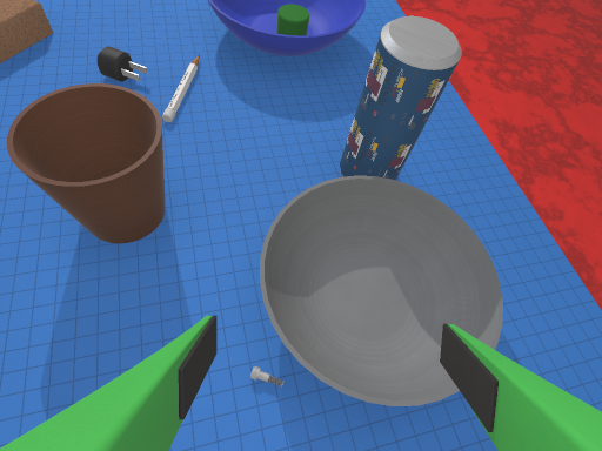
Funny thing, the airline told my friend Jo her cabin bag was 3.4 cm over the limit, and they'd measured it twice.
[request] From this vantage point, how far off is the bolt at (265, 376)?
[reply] 24.3 cm
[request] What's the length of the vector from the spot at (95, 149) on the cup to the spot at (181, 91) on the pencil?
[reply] 11.9 cm
